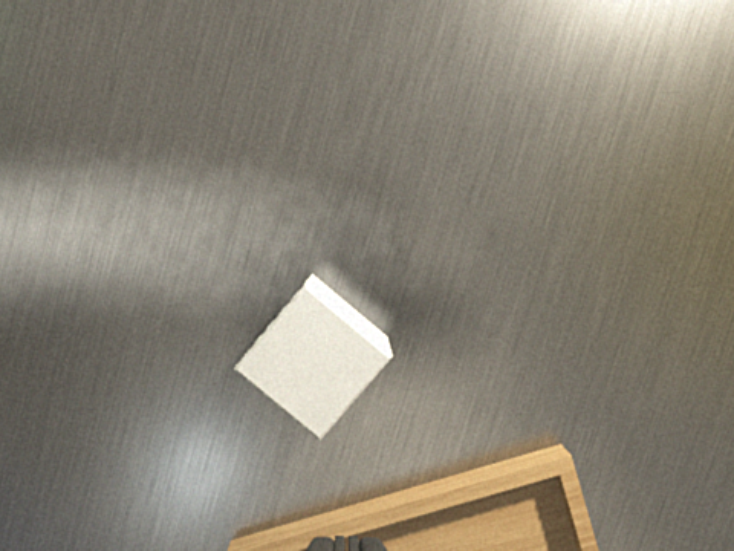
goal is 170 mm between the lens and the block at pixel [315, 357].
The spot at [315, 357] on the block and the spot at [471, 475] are 88 mm apart.
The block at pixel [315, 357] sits 222 mm from the camera.
